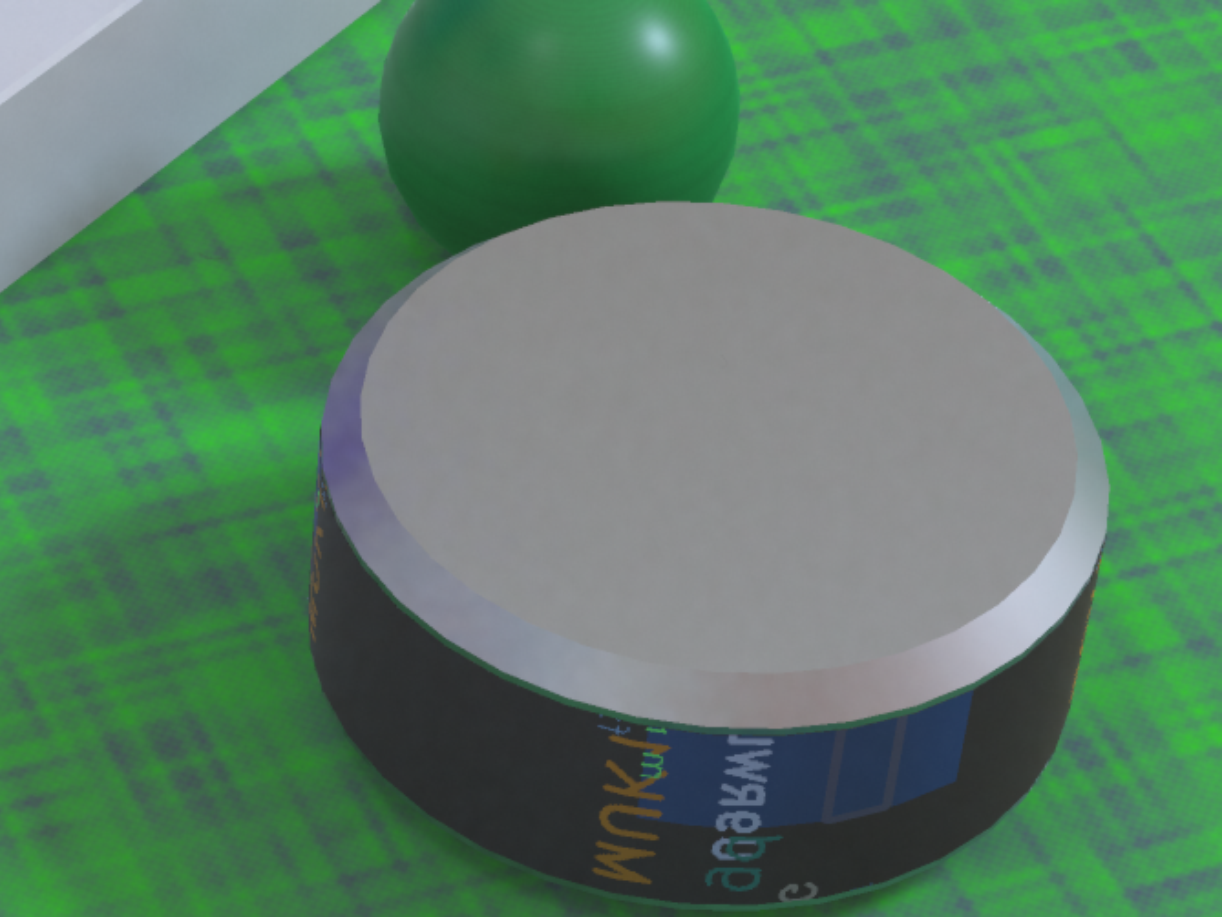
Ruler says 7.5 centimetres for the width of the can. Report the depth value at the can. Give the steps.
Physical span = 7.5 cm, as given
Edges: (315, 500), (1089, 611)
Apparent span = √((1089 - 315)² + (611 - 500)²) = 782 px
Focal length ≈ 5360 px
Distance from the camera = focal length × physical span / apparent span = 5360 × 7.5 / 782 = 51.4 cm
